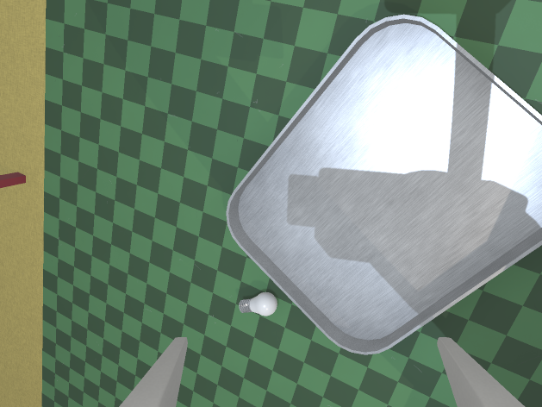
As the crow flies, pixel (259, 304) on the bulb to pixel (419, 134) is 9 inches.
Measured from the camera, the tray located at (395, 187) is 13 inches away.
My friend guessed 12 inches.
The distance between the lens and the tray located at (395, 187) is 13 inches.
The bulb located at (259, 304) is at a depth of 15 inches.
